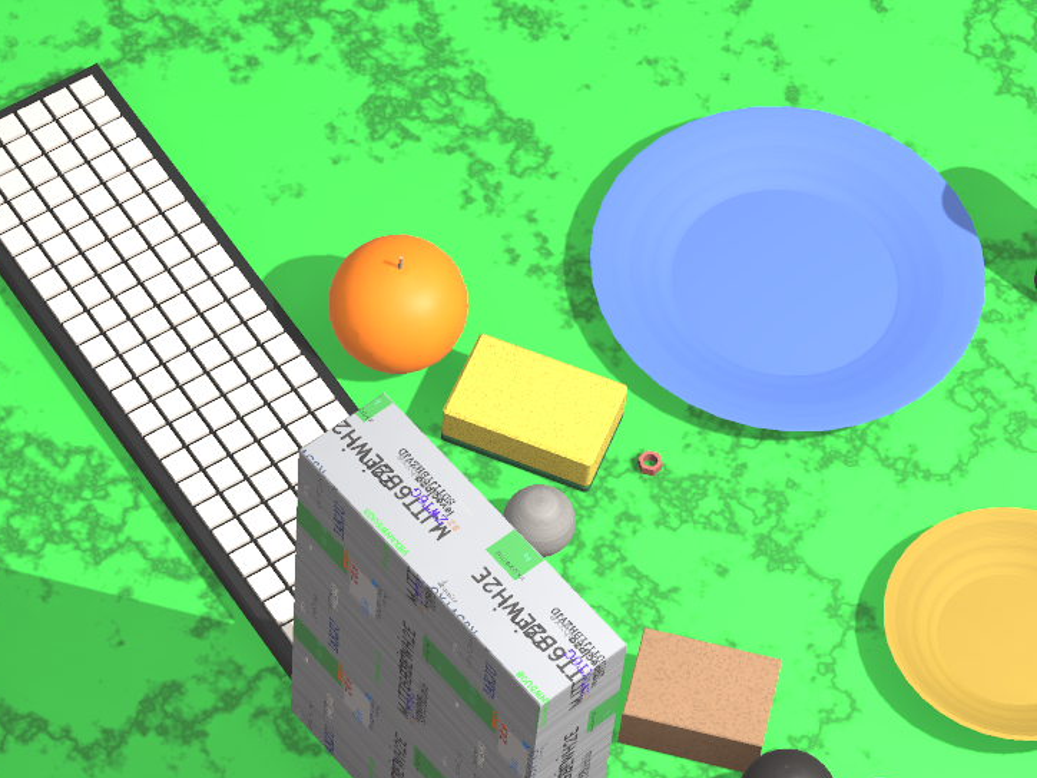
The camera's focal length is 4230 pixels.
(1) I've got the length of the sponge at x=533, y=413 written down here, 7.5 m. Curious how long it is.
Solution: 7.5 m can't be right. It looks like about 0.1 m.
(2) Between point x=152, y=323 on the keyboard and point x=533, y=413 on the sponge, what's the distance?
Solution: 0.24 m
